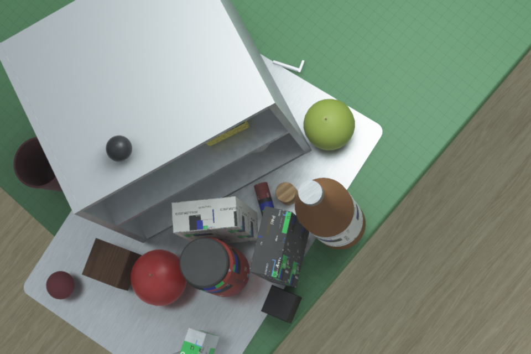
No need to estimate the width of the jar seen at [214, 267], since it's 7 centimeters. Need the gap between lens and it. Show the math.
Physical span ~ 7.0 cm (as stated)
Edge pixels: (202, 290), (226, 244)
Span in the image = sqrt((226 - 202)**2 + (290 - 244)**2) = 52 px
Focal length ~ 1240 px
Depth = focal length * physical span / span in the image = 1240 * 7.0 / 52 = 166.9 cm
